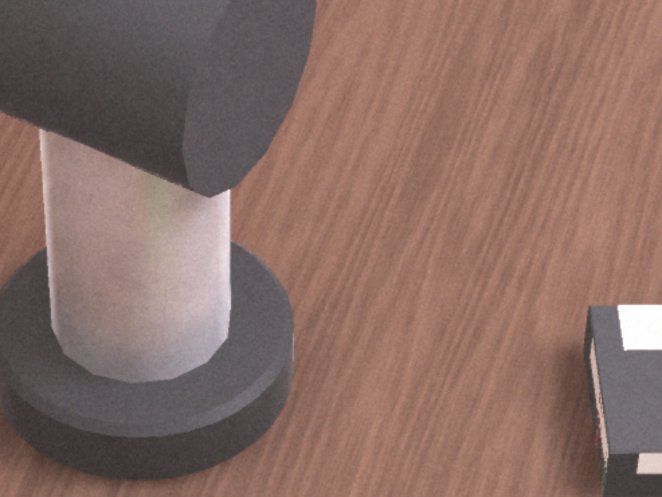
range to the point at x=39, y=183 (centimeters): 133.5
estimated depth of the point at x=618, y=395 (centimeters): 120.4
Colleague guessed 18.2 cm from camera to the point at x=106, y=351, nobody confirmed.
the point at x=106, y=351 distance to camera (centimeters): 118.5
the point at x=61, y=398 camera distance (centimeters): 118.7
